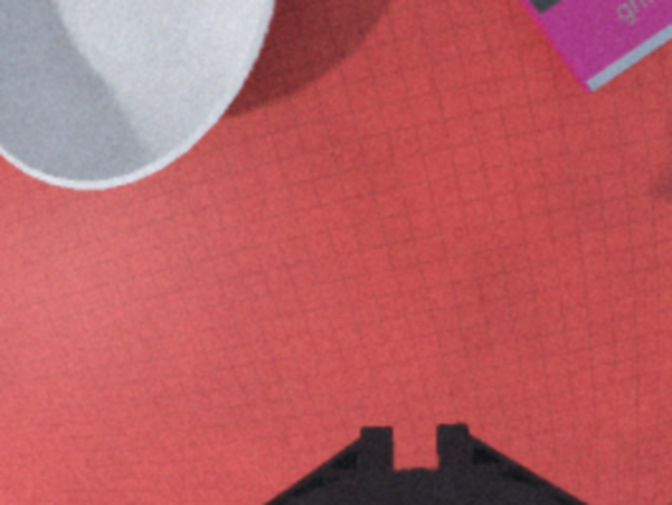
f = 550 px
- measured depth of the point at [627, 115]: 19.1 centimeters
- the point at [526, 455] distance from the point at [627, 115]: 17.6 centimeters
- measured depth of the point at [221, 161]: 23 centimeters
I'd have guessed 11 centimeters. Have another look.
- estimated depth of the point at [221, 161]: 23 centimeters
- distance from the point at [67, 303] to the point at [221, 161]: 12.5 centimeters
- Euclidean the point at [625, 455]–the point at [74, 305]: 30.6 centimeters
